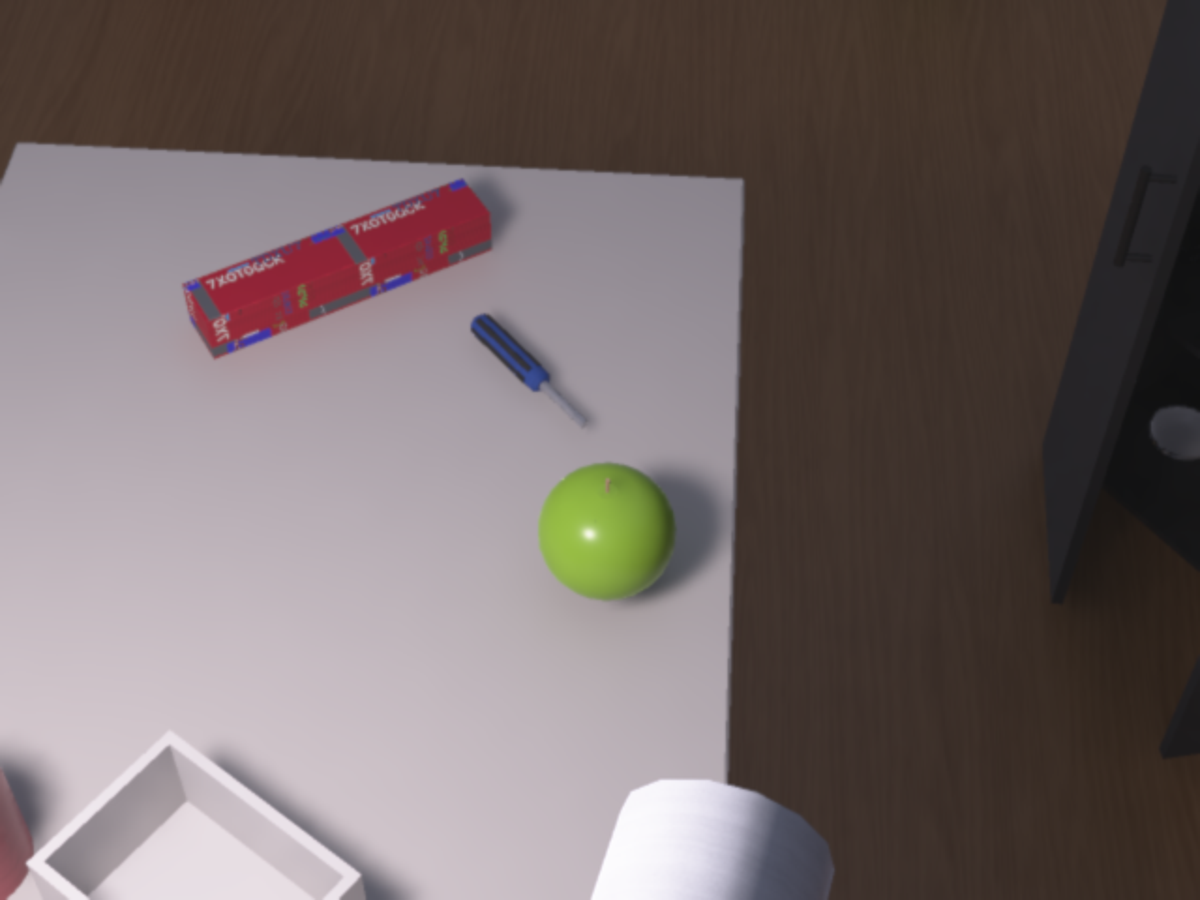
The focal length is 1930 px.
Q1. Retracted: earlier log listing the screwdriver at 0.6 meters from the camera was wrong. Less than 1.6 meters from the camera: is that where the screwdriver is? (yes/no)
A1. Yes

